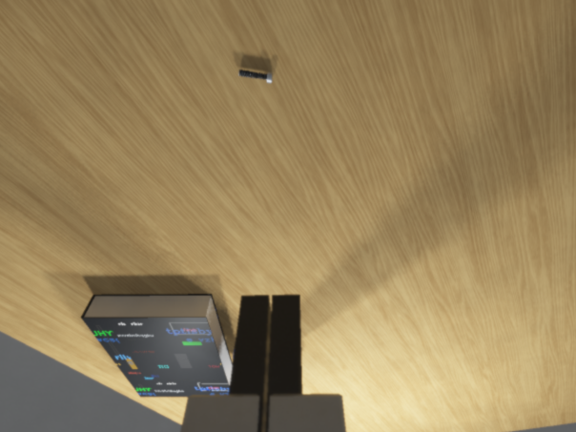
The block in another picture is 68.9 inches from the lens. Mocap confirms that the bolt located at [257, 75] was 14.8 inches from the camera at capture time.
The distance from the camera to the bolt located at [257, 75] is 14.8 inches.
